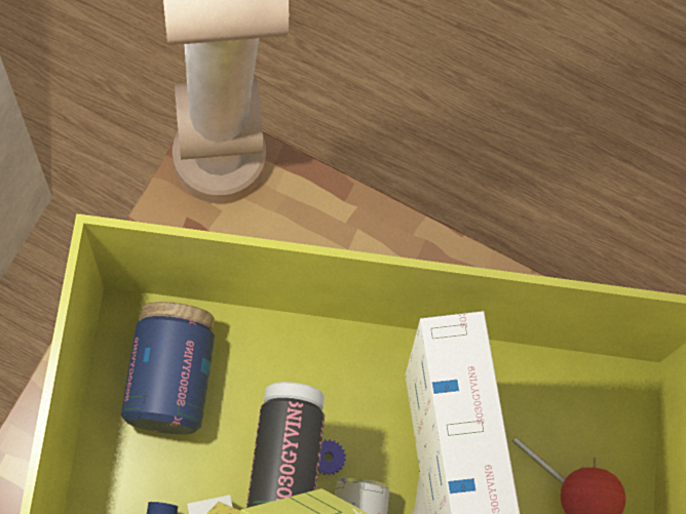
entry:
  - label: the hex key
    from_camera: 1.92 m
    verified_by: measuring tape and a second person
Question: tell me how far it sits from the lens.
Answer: 1.92 m

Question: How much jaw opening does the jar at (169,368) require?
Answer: 0.11 m

